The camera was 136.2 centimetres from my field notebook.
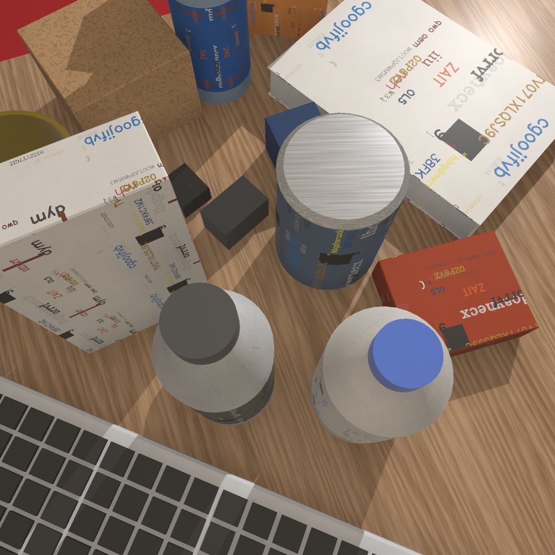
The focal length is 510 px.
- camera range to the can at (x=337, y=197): 27.2 centimetres.
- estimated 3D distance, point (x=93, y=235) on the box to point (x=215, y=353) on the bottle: 8.1 centimetres.
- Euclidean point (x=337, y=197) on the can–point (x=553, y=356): 20.4 centimetres.
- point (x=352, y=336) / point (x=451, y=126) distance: 21.3 centimetres.
